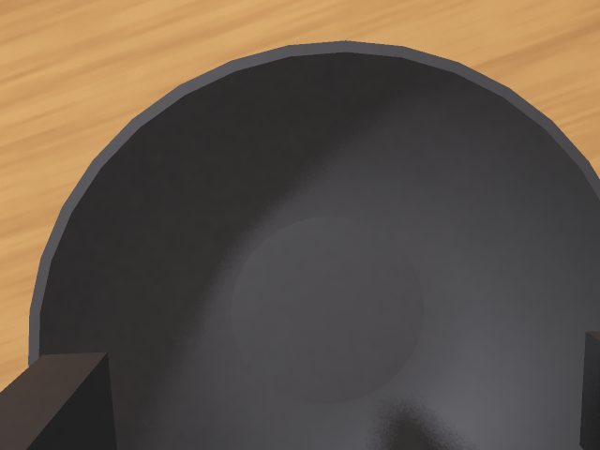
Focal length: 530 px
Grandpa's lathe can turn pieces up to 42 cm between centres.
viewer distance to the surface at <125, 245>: 17.5 cm.
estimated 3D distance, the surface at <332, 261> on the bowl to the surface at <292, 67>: 7.8 cm.
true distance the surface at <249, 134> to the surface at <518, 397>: 13.3 cm.
